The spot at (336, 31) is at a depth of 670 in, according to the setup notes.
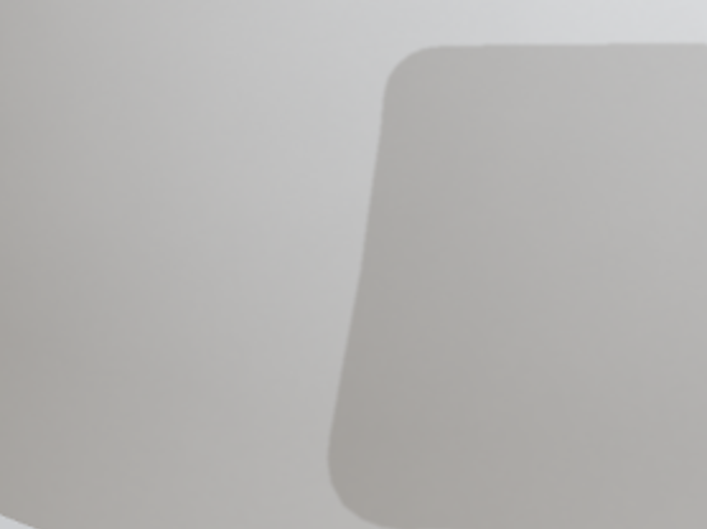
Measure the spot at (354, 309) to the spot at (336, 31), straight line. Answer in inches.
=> 1 in
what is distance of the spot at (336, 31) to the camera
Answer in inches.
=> It looks closer to 3 in, so I'd double-check that 670 in.
